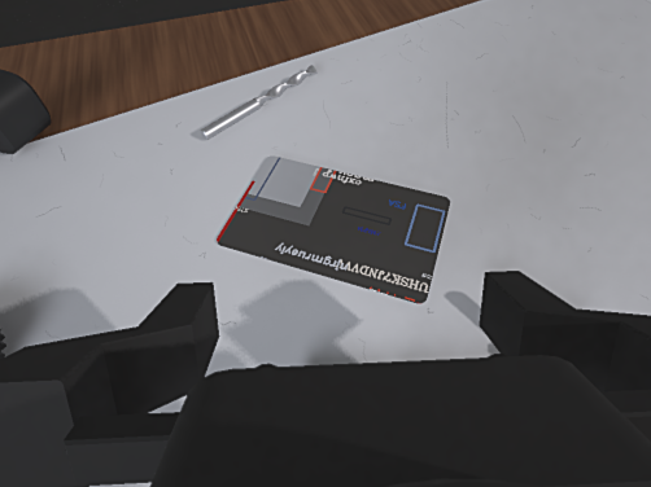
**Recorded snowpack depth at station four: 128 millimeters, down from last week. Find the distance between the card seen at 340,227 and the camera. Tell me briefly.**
The card seen at 340,227 is at a depth of 174 millimeters.

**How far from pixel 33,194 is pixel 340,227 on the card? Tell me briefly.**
The Euclidean distance from pixel 340,227 on the card to pixel 33,194 measures 138 millimeters.

